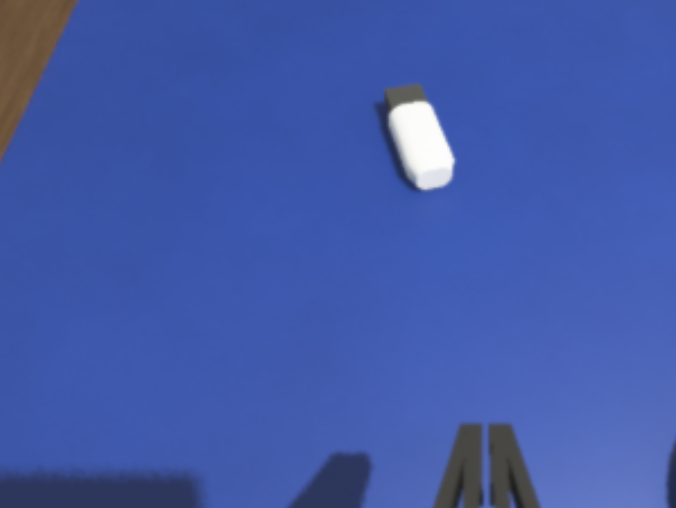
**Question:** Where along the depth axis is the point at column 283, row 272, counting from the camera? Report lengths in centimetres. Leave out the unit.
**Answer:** 24.1

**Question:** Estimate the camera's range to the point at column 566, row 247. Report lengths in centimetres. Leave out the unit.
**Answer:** 23.5

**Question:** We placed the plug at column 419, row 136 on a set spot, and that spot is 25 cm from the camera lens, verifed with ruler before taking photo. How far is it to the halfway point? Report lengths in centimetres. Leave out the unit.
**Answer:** 12.5

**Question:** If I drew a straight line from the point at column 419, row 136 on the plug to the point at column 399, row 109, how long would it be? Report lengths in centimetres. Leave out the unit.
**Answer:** 1.7

